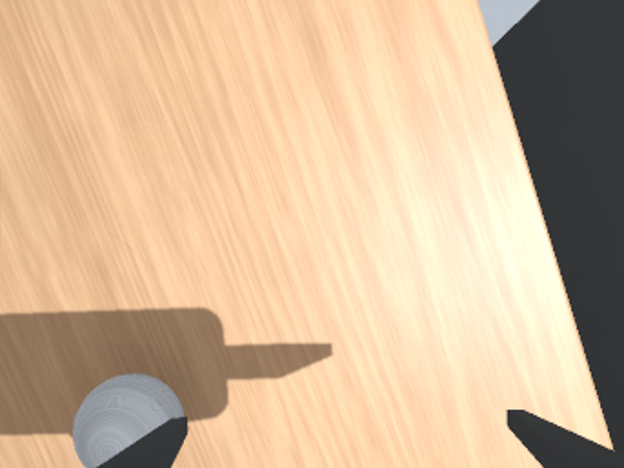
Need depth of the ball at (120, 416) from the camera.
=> ~172 mm
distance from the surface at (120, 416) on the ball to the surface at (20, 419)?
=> ~84 mm
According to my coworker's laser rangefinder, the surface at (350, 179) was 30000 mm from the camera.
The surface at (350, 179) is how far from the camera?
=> About 218 mm, going by the photo. Is 30000 mm a typo?
